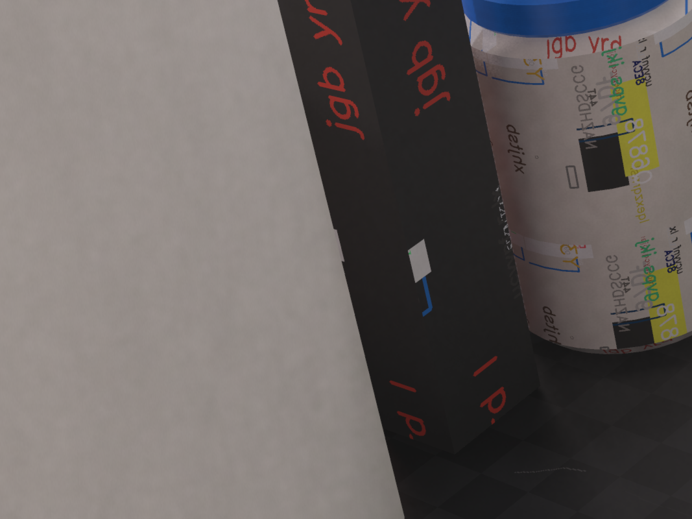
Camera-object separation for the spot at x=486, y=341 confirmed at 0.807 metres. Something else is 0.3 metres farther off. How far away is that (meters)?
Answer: 1.107
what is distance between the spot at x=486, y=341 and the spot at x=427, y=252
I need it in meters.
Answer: 0.049
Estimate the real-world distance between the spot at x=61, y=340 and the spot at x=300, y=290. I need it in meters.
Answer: 0.209
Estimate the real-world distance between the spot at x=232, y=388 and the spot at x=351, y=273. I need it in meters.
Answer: 0.207
